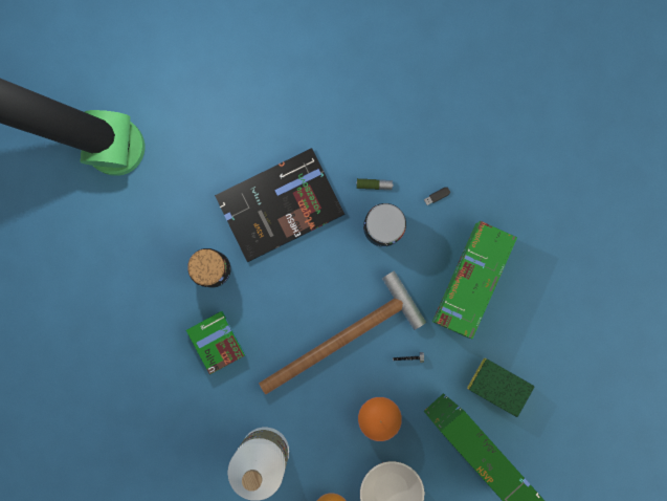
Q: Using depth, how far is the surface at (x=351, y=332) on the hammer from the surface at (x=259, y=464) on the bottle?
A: 1.1 feet
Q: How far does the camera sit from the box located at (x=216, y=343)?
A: 6.1 feet
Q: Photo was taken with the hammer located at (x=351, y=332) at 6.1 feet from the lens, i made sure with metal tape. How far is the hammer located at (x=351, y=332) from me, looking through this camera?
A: 6.1 feet
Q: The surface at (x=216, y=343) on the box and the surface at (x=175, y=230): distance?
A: 0.7 feet
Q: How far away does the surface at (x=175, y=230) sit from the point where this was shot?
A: 6.2 feet
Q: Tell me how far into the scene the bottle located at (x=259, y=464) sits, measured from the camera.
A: 5.3 feet
